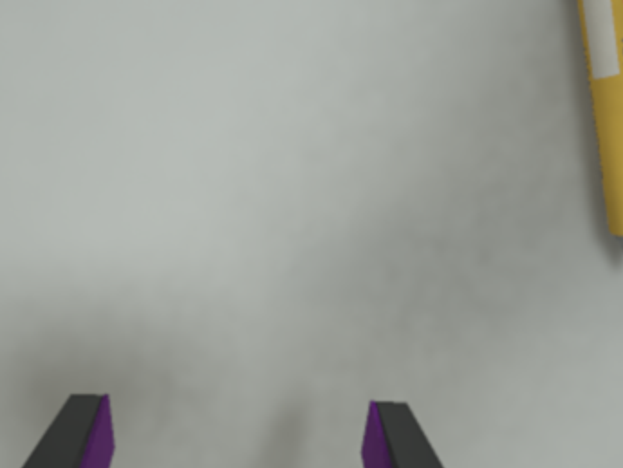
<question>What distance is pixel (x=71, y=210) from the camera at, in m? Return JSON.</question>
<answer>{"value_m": 0.169}</answer>
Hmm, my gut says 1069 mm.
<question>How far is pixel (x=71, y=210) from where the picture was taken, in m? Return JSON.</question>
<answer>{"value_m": 0.169}</answer>
